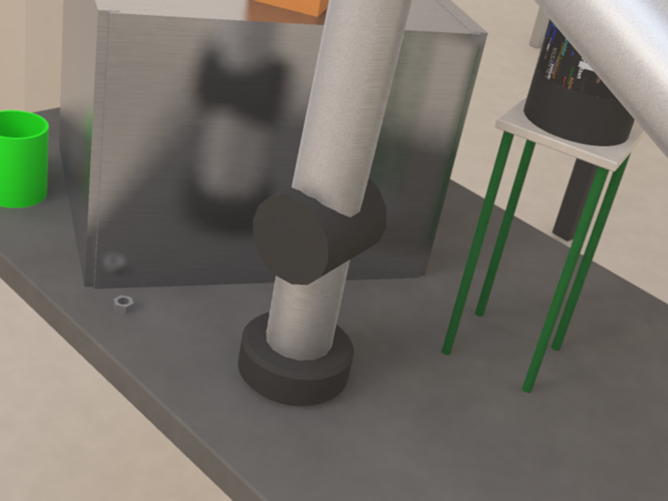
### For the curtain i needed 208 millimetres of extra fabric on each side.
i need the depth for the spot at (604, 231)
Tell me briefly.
Around 2957 millimetres.

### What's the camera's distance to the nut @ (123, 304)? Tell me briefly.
The depth is 892 millimetres.

